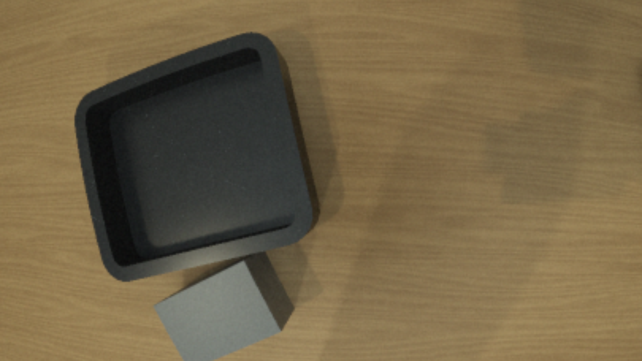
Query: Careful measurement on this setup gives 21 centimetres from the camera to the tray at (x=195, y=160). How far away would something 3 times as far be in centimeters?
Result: 63 centimetres.
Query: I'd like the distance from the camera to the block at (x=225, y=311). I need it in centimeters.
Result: 18 centimetres.
